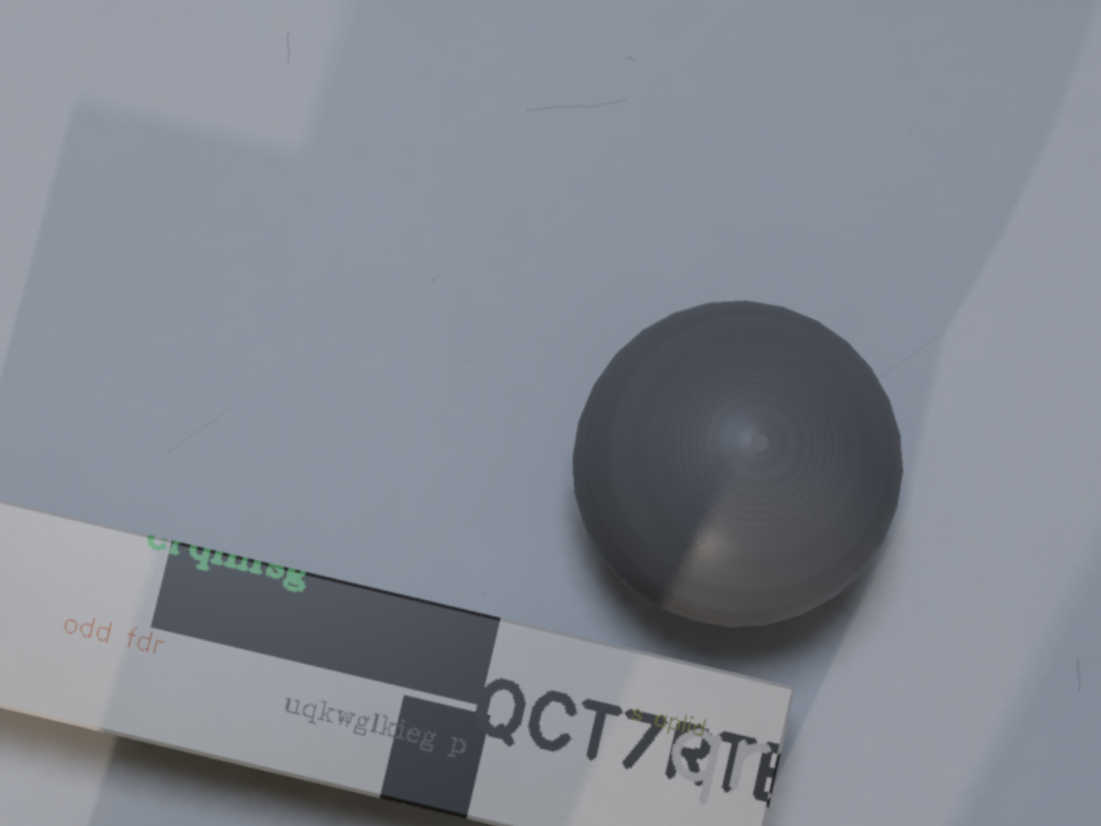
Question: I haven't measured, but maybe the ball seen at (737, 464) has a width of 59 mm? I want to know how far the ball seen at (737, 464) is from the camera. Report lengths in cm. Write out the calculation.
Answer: True size ≈ 6.5 cm
Endpoints: (586, 404), (890, 525)
Size in the image = √((890 - 586)² + (525 - 404)²) = 327 px
Focal length ≈ 2690 px
Depth = focal length · true size / size in the image = 2690 · 6.5 / 327 = 53.5 cm
